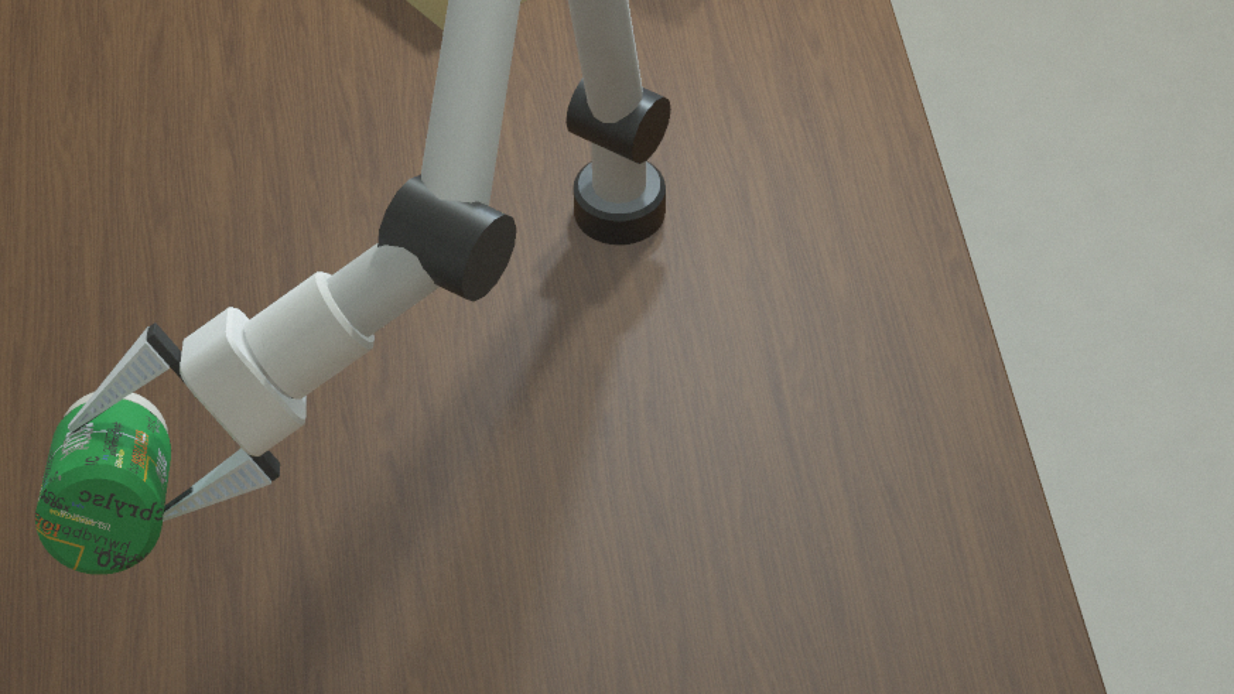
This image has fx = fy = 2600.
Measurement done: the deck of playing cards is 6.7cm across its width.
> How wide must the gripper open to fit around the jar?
About 7cm
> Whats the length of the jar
About 10cm
